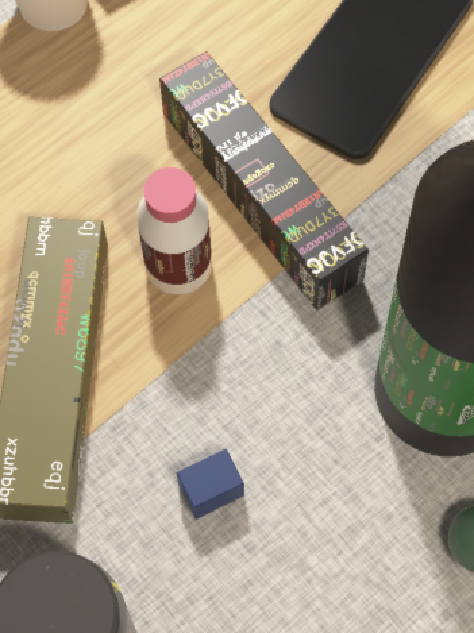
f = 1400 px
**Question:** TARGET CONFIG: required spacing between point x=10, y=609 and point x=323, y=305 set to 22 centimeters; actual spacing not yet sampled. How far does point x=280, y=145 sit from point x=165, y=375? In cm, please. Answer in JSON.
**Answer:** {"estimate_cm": 16.2}

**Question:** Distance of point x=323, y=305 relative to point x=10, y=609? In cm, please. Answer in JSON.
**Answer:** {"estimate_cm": 29}

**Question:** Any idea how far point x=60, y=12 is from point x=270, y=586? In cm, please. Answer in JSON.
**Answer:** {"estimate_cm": 41.2}

